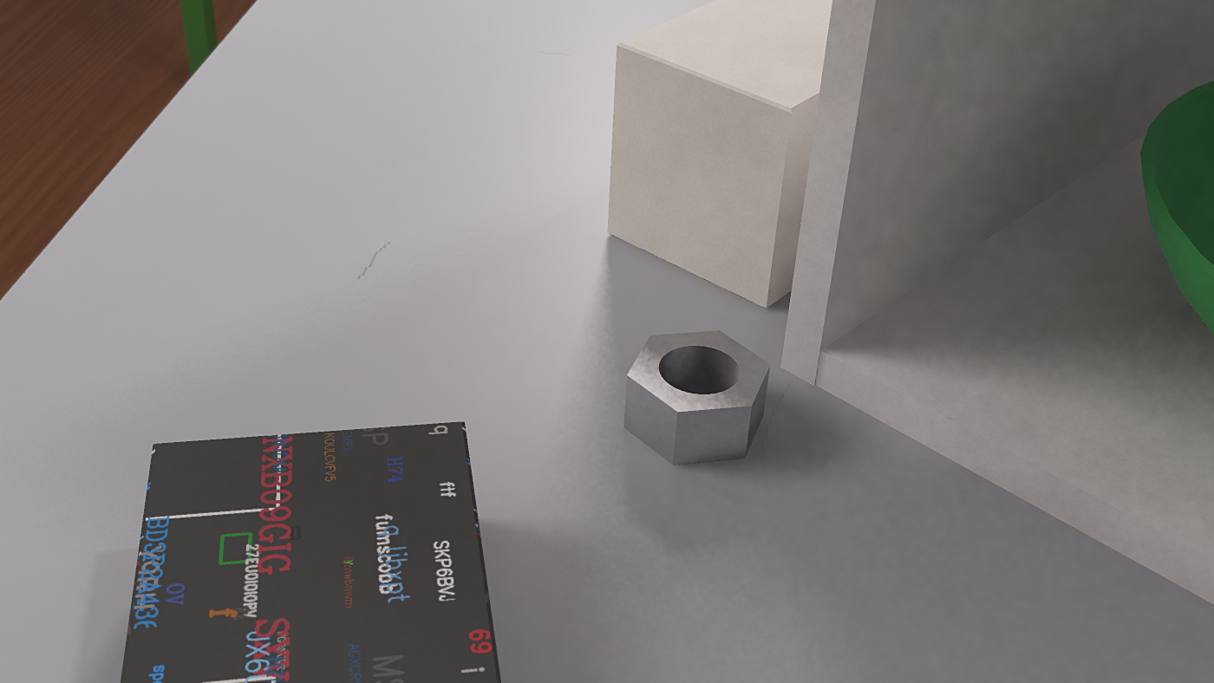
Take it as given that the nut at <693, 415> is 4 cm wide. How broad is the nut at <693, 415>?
4 cm wide.
